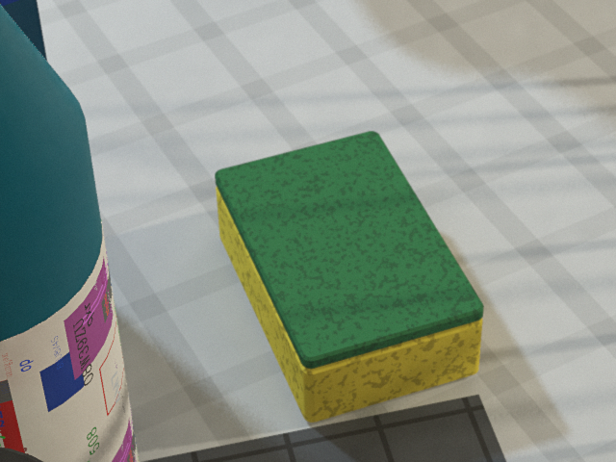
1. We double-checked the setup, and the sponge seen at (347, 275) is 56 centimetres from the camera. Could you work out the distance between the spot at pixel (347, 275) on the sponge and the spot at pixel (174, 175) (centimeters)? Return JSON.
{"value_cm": 12.2}
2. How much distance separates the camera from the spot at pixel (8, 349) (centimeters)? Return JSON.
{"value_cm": 39.3}
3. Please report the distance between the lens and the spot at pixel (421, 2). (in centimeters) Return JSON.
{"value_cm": 73.5}
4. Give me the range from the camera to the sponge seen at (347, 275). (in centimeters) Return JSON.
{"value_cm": 56}
